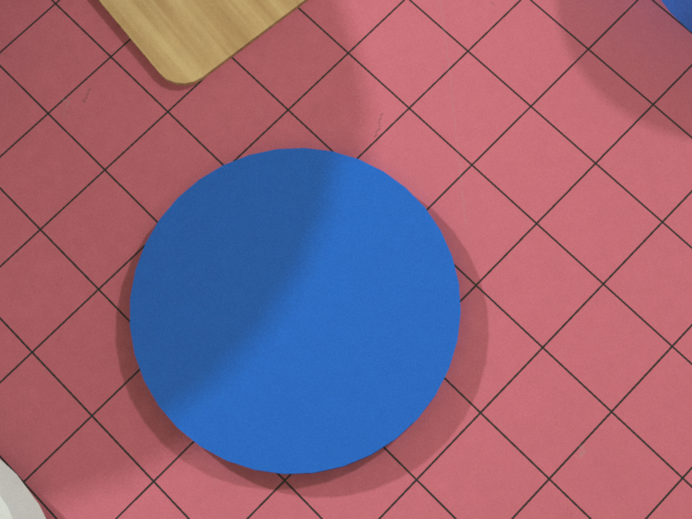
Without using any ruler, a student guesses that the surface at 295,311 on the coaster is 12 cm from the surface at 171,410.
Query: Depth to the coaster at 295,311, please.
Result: About 30.4 cm.
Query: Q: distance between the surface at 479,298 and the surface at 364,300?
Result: About 3.4 cm.
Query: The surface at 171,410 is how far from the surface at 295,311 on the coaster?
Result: About 4.5 cm.
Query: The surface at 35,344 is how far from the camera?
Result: About 30.8 cm.
